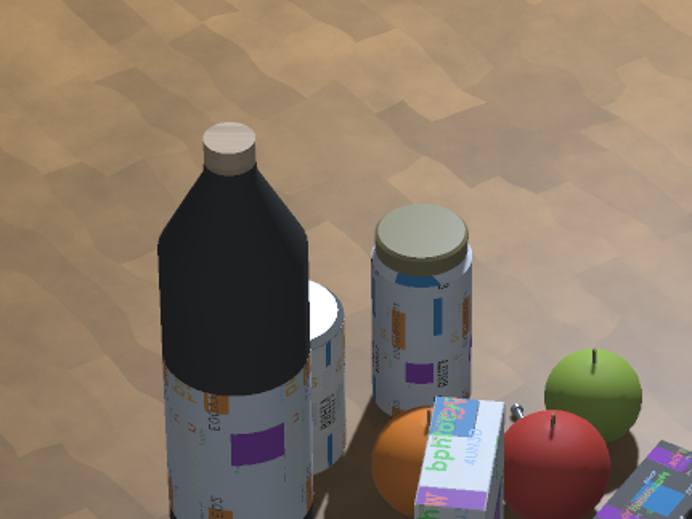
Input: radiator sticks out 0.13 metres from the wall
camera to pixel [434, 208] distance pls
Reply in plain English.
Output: 2.89 metres or so.
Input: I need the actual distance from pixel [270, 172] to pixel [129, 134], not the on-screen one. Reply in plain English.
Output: Around 0.11 metres.
